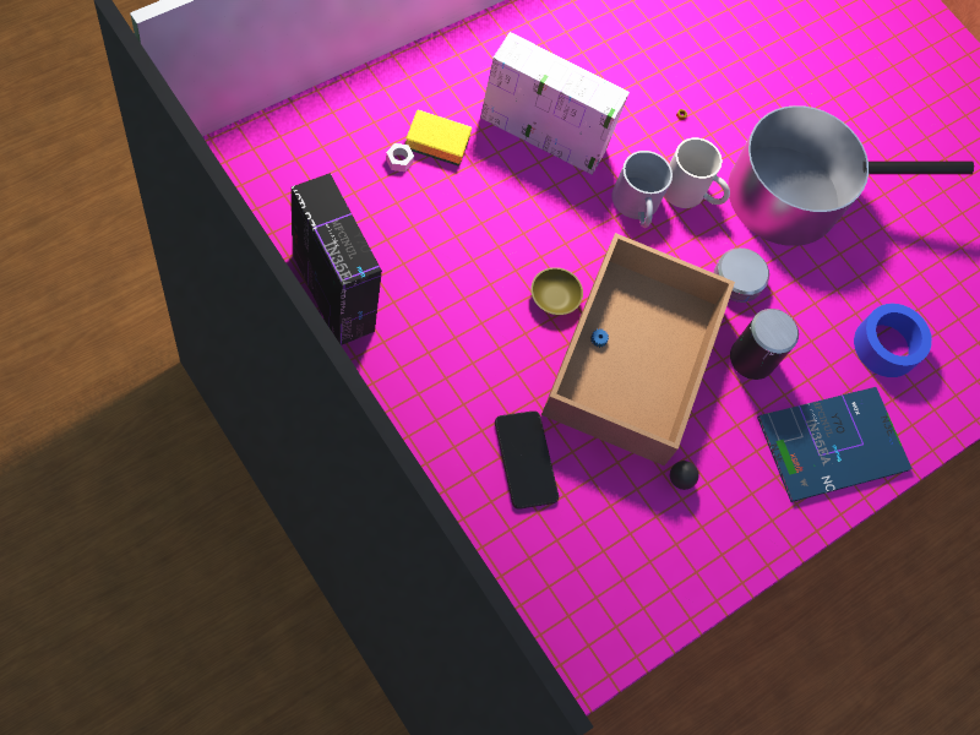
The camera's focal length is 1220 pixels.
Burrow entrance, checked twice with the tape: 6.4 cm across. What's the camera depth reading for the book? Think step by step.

True size ≈ 14.2 cm
Edges: (823, 399), (846, 487)
Apparent size = √((846 − 823)² + (487 − 399)²) = 91 px
Depth = focal length × true size / apparent size = 1220 × 14.2 / 91 = 190.4 cm
